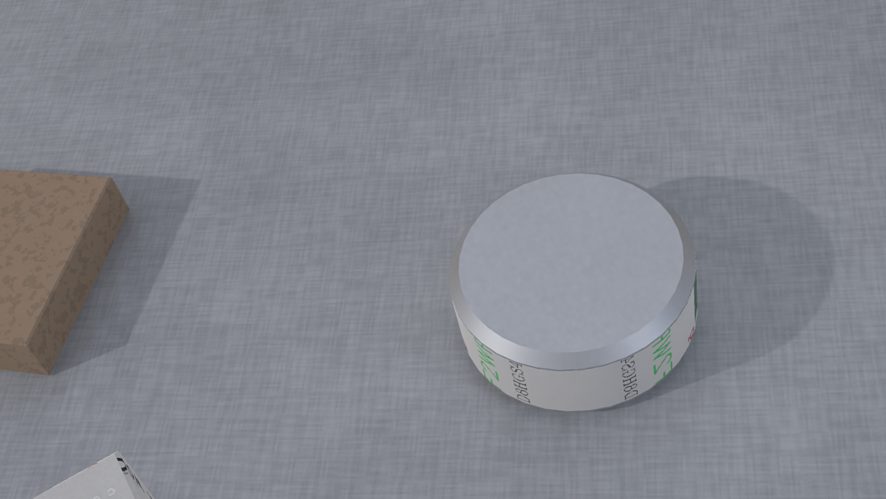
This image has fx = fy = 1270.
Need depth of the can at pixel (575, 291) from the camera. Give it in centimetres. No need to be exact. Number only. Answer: 43
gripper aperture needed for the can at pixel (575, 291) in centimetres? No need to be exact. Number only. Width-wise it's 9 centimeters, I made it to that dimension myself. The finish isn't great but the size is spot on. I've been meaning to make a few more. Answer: 9
